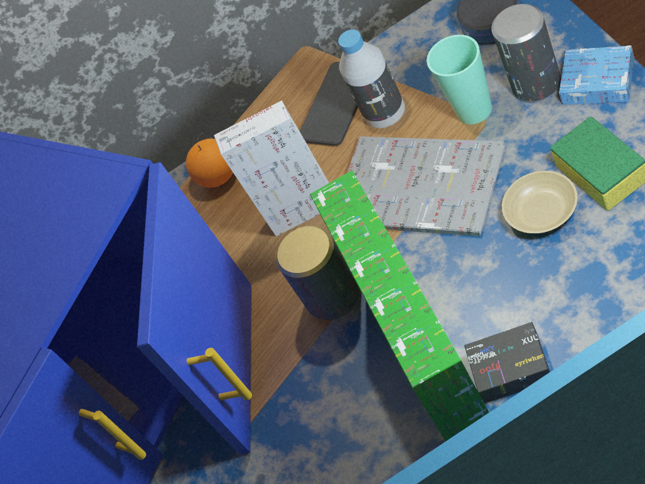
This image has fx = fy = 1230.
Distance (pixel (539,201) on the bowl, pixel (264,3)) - 2.5 feet.
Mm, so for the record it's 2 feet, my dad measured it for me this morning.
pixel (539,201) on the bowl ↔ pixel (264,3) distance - 2 feet.
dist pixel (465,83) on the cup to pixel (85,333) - 1.6 feet.
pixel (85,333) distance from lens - 4.4 feet.
